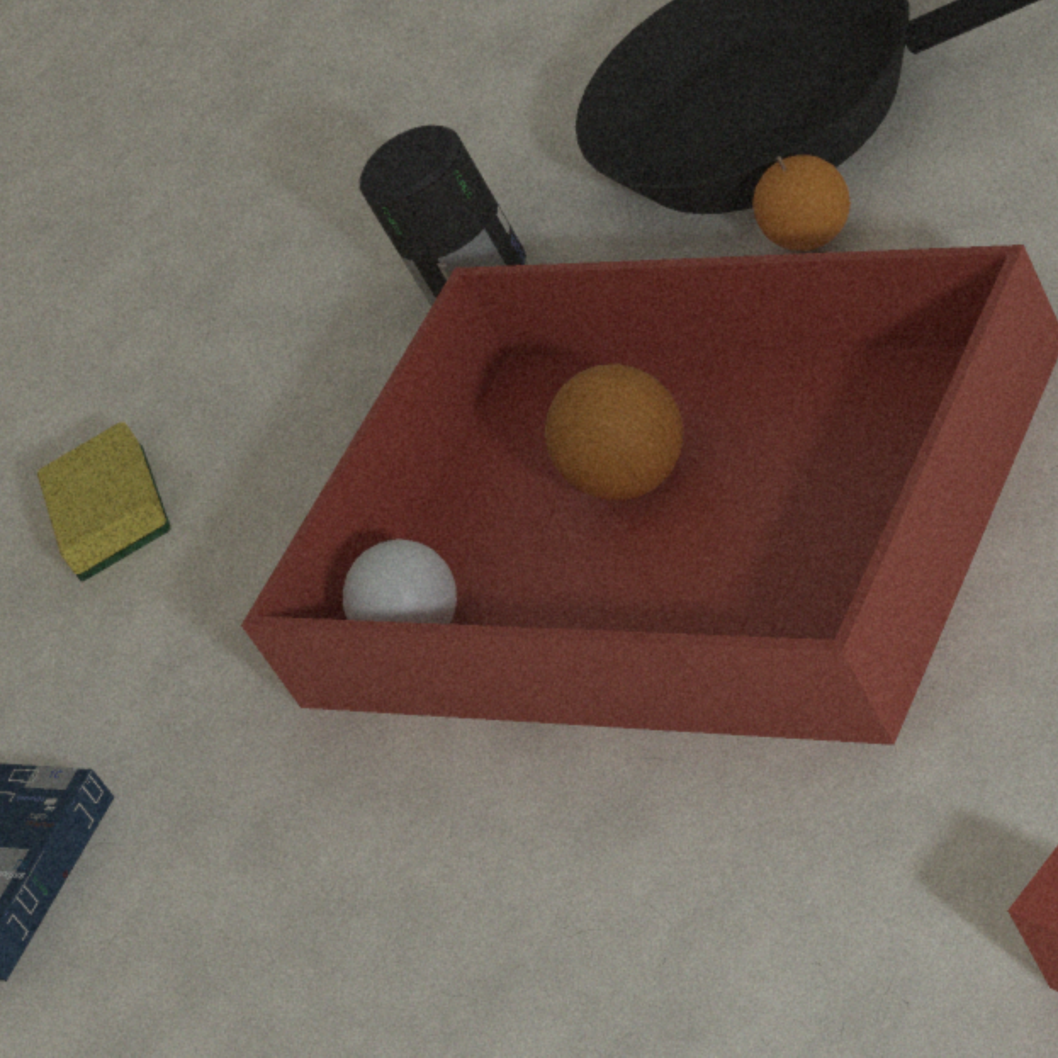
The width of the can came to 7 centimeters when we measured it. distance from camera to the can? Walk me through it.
Actual size ≈ 7.0 cm (as stated)
Endpoints: (390, 240), (486, 184)
Size in pixels = √((486 - 390)² + (240 - 184)²) = 111 px
Focal length ≈ 3070 px
Depth = focal length · actual size / size in pixels = 3070 · 7.0 / 111 = 193.6 cm
